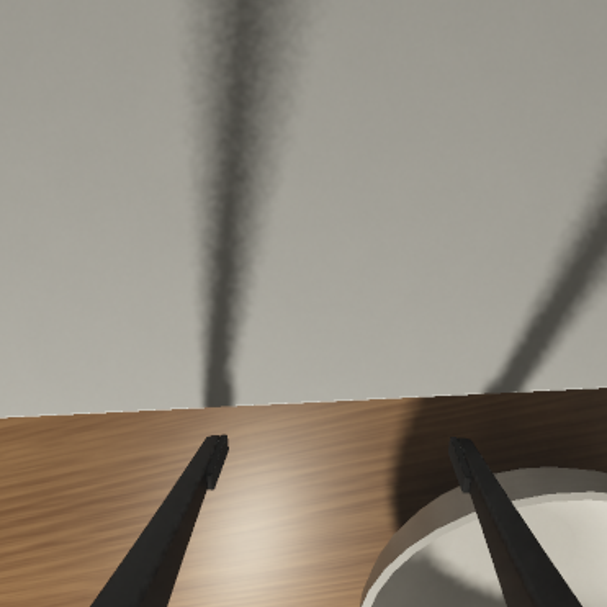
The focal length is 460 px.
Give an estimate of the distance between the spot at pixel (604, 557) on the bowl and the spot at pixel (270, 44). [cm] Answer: 21.2 cm.
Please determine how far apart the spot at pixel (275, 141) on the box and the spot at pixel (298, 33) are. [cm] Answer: 2 cm.
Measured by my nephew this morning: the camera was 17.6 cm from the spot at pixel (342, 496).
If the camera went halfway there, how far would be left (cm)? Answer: 8.8 cm.
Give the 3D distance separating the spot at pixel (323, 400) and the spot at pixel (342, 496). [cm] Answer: 7.3 cm.
